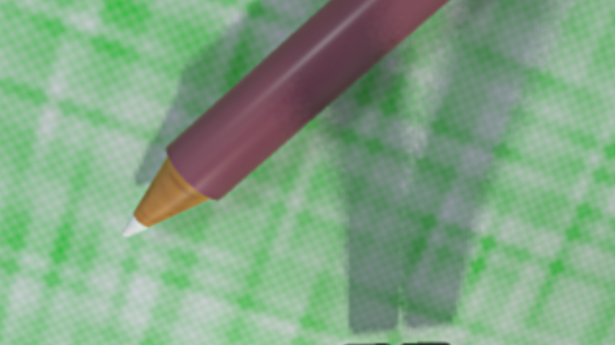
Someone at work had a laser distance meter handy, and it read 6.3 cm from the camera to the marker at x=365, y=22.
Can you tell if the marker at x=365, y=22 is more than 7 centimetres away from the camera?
nope
